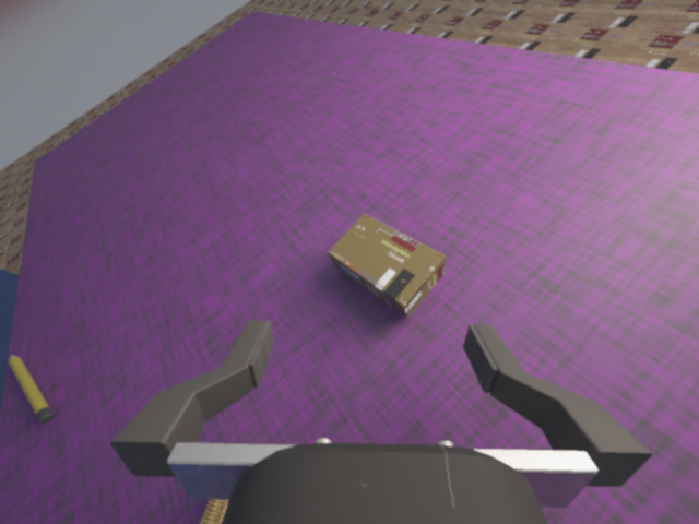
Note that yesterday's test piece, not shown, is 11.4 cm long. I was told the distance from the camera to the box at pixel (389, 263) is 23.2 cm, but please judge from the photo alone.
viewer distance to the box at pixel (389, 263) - 19.9 cm.
